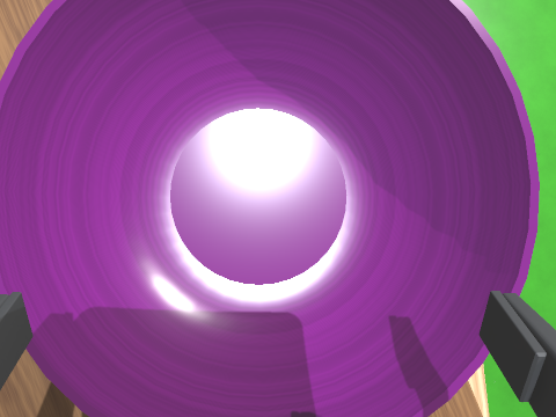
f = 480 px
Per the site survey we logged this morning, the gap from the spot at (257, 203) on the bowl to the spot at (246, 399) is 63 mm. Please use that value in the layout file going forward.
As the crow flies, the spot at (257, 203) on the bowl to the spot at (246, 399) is 63 mm.
